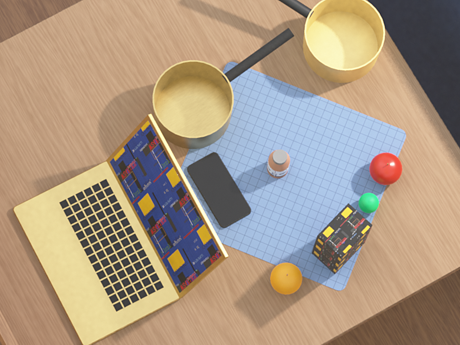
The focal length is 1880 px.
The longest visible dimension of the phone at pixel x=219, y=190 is 0.15 metres.
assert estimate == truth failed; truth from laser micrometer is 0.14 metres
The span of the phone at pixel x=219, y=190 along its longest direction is 0.14 metres.
